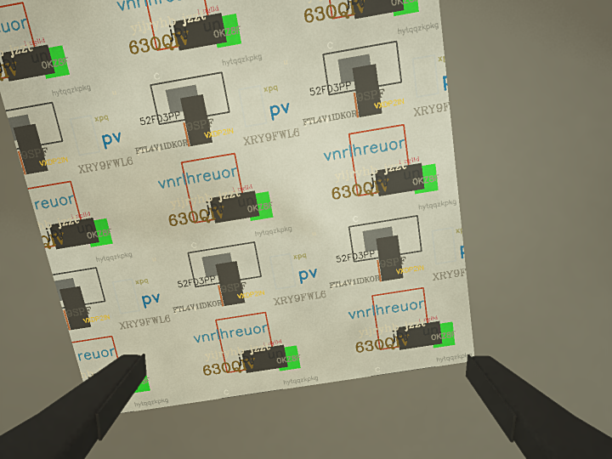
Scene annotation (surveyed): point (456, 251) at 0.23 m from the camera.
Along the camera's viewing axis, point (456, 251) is 0.23 m out.
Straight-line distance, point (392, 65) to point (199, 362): 0.198 m.
